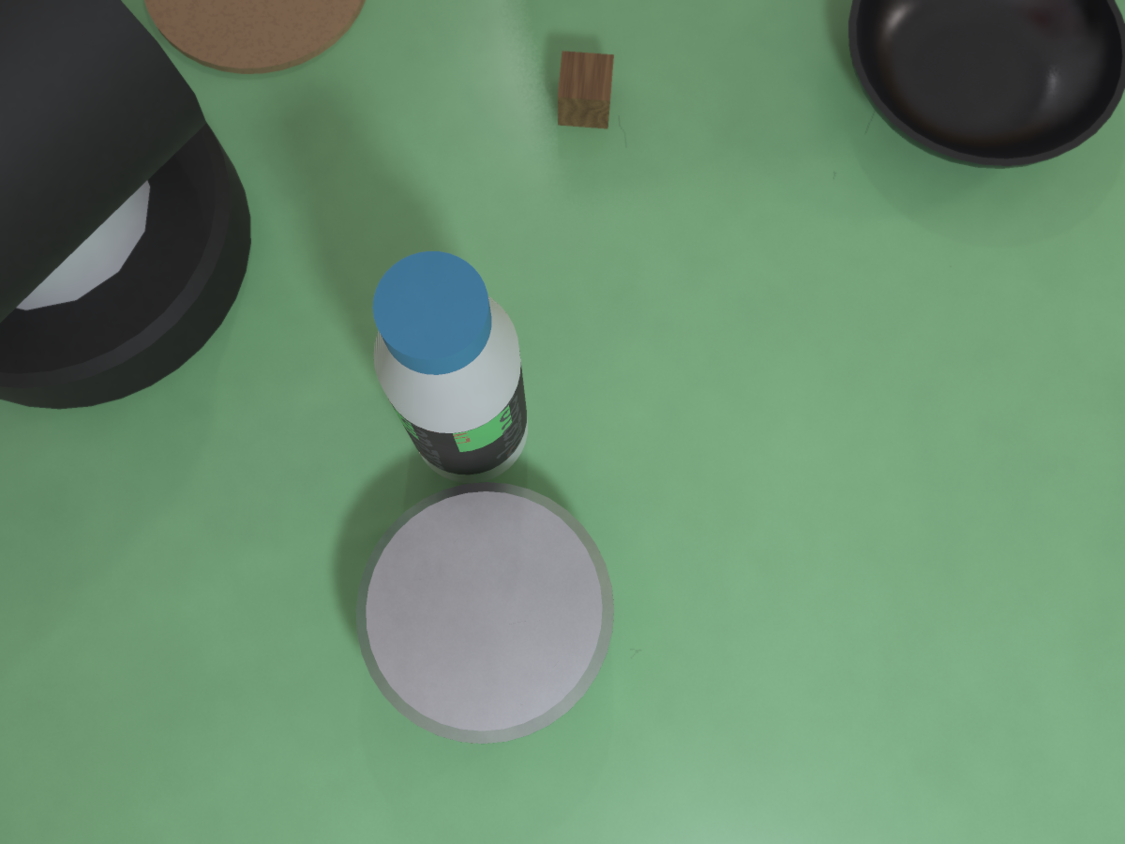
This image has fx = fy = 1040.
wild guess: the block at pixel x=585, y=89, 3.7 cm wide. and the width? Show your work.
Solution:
Depth ≈ 40.3 cm
Opposite edges: (559, 87), (610, 91)
Apparent size = √((610 − 559)² + (91 − 87)²) = 51 px
Real size = depth × apparent size ÷ focal length = 40.3 × 51 ÷ 1040 = 2.0 cm
